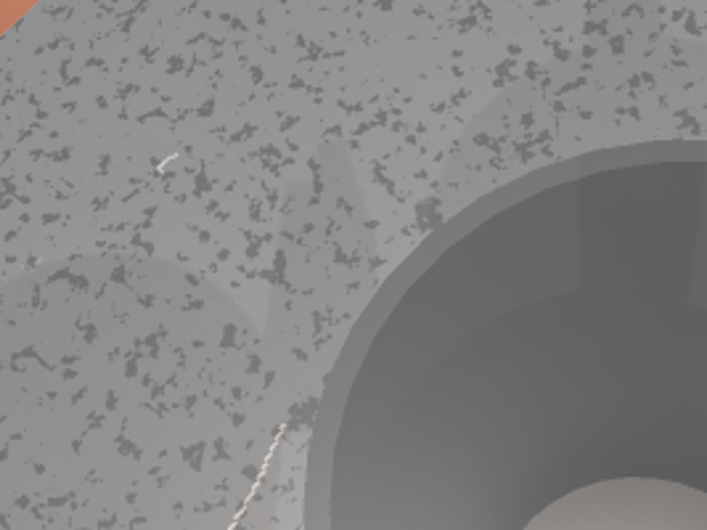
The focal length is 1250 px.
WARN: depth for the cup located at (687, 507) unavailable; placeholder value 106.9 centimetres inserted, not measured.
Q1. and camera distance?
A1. Its depth is about 22.1 centimetres.

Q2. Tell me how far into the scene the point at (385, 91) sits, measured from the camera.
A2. I'd estimate 27.3 centimetres.

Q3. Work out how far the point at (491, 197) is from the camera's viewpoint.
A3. 15.1 centimetres from the camera.

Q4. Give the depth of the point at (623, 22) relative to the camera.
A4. It's roughly 27.2 centimetres from the lens.

